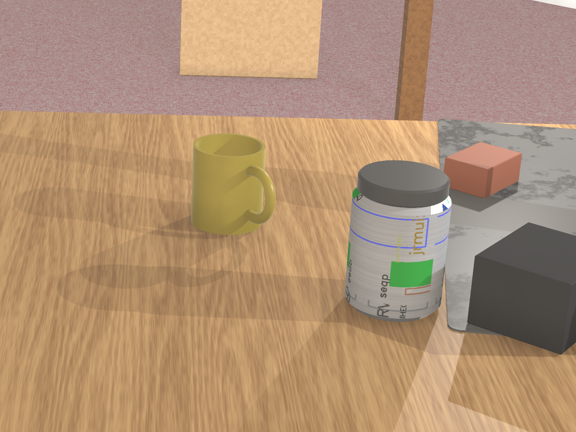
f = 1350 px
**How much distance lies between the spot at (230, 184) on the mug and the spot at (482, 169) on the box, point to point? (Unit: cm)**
28.9

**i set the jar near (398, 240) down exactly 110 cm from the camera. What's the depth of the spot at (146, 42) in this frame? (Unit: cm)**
435.5

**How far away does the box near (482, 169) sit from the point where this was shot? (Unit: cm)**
140.2

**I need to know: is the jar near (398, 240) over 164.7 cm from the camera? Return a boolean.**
False

